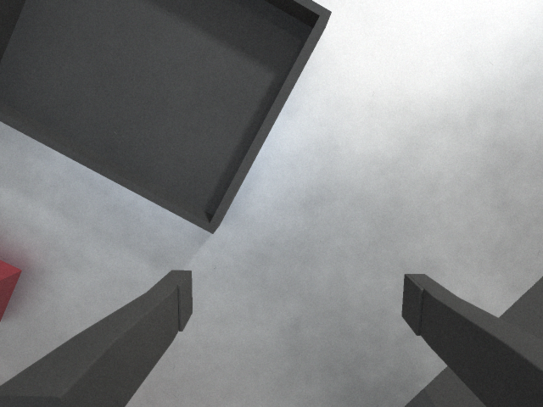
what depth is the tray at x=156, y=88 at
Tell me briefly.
That's 265 mm.
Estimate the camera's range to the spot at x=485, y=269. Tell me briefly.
I'd estimate 285 mm.
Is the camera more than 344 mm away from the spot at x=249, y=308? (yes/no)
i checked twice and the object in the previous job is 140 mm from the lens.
no
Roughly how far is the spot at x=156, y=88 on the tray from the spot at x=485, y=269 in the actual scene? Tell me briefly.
Somewhere around 296 mm.
